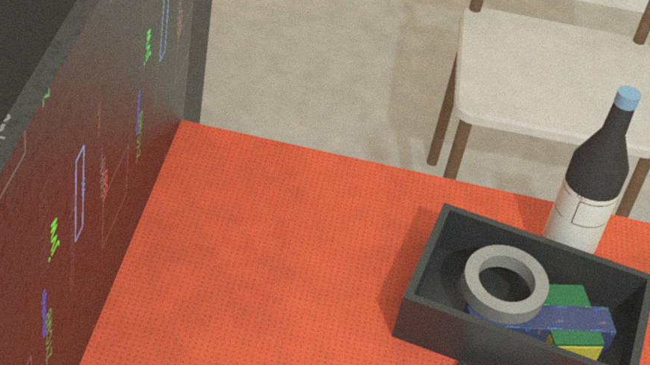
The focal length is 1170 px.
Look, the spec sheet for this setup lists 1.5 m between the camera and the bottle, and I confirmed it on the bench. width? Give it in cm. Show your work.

Depth = 150.0 cm, as given
Edges: (572, 156), (626, 176)
Apparent span = √((626 - 572)² + (176 - 156)²) = 58 px
Real span = depth × apparent span / focal length = 150.0 × 58 / 1170 = 7.4 cm
